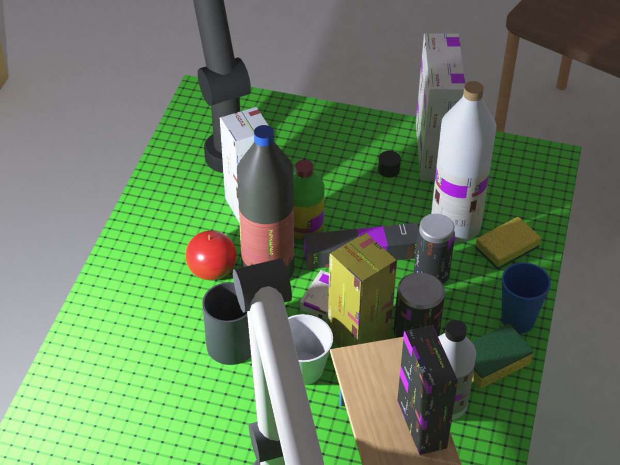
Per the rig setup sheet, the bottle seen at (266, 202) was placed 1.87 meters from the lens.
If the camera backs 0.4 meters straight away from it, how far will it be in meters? 2.27
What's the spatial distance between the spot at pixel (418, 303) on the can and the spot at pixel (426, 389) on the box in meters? 0.3
